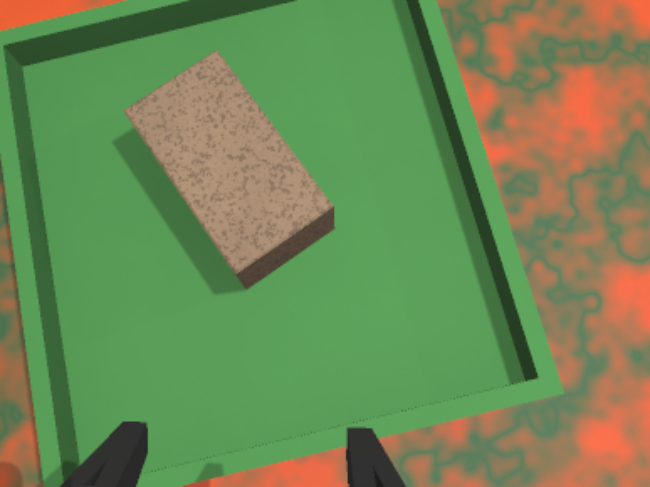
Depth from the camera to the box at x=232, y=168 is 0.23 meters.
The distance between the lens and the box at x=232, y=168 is 0.23 meters.
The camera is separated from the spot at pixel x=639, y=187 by 0.26 meters.
